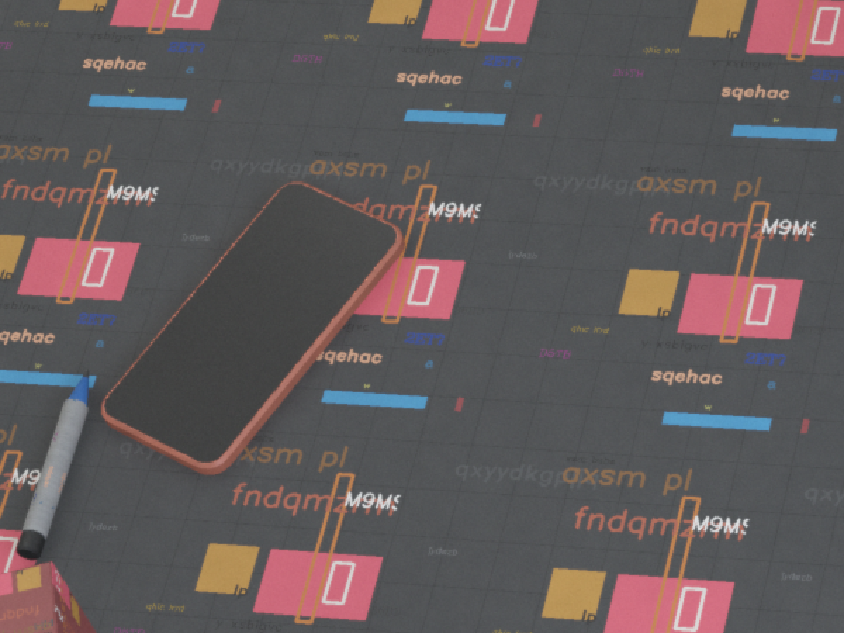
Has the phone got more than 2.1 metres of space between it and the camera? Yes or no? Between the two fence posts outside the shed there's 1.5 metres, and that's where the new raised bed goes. no
